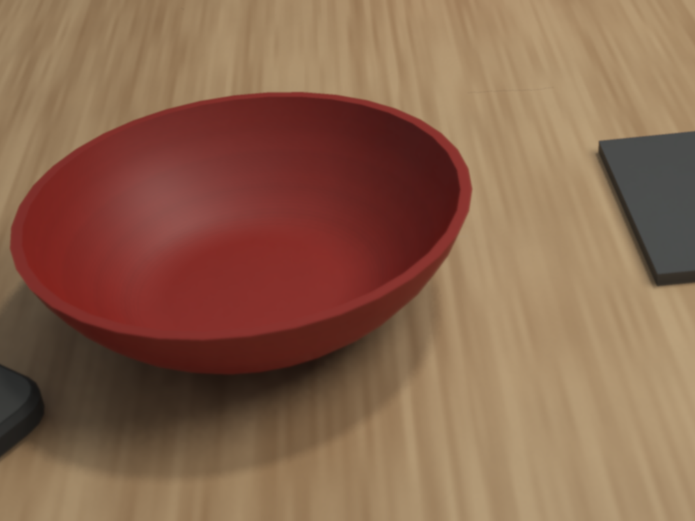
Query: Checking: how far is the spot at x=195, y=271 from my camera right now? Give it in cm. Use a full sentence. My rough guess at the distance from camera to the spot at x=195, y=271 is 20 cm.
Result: Along the camera's viewing axis, the spot at x=195, y=271 is 35 cm out.
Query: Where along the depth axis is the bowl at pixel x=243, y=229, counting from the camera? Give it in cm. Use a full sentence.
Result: Relative to the camera, the bowl at pixel x=243, y=229 sits at a depth of 37 cm.
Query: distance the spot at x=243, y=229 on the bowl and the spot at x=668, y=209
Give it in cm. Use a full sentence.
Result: A string stretched from the spot at x=243, y=229 on the bowl to the spot at x=668, y=209 would measure 12 cm.
